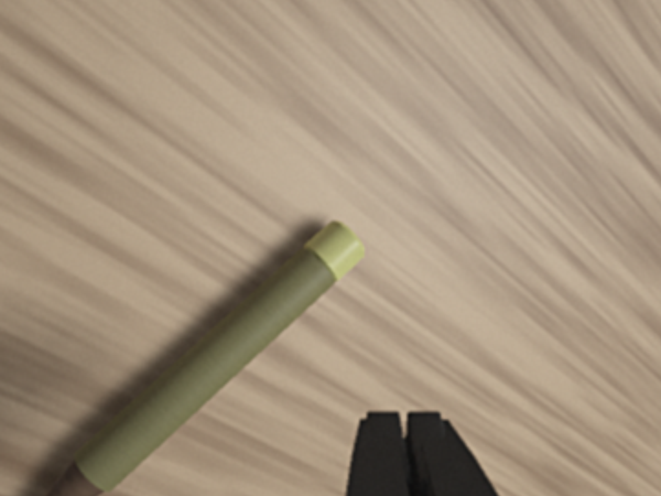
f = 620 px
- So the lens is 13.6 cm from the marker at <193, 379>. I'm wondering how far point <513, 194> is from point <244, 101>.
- 8.3 cm
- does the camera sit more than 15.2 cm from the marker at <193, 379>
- No
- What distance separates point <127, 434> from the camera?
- It's 13.2 cm away.
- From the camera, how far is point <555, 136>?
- That's 18.2 cm.
